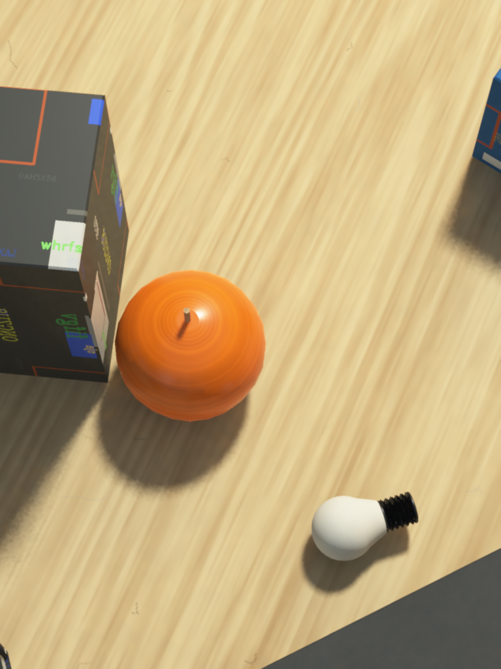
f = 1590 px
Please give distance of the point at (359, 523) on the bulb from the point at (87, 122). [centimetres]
19 cm.

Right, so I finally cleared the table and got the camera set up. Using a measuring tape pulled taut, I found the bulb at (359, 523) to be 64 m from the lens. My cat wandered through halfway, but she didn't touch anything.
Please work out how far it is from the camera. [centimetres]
Roughly 64 cm. The 64 m figure must have the wrong number or unit.

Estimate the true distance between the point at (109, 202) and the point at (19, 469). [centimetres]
12 cm.

